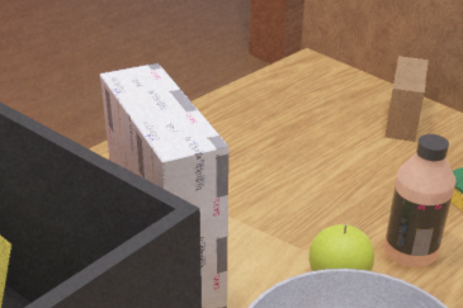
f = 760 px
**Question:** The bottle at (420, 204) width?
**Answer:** Somewhere near 55mm.

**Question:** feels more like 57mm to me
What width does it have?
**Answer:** About 55mm across.

